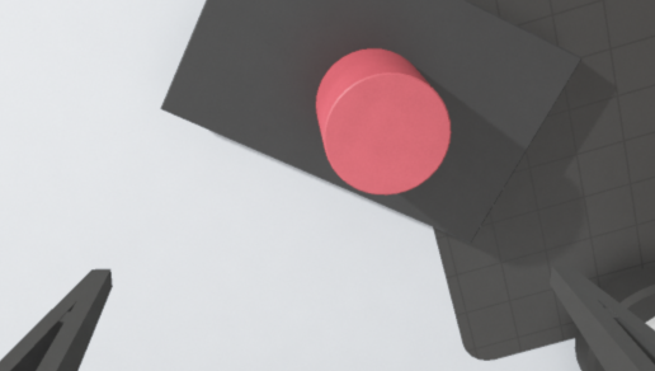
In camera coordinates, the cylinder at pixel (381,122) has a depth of 29.6 cm.
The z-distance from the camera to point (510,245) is 40.6 cm.
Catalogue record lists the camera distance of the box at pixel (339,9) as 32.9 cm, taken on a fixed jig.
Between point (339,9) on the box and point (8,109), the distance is 17.1 cm.
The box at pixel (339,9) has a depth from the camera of 32.9 cm.
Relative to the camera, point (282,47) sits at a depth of 33.3 cm.
